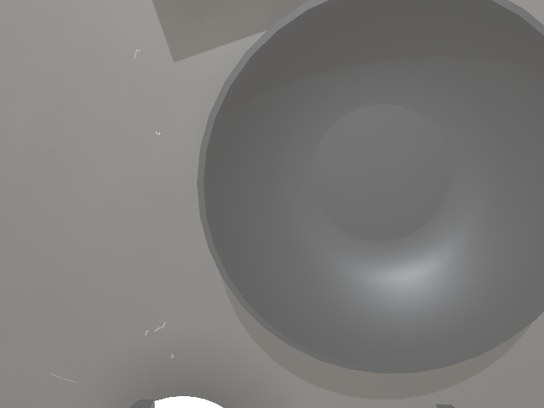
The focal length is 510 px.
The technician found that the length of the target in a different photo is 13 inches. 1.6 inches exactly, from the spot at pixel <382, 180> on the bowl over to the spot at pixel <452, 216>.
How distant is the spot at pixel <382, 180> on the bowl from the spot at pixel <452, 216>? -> 1.6 inches
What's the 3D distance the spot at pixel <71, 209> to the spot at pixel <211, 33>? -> 4.7 inches
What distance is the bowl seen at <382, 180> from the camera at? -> 10.3 inches
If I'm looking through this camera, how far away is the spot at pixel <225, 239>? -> 9.4 inches
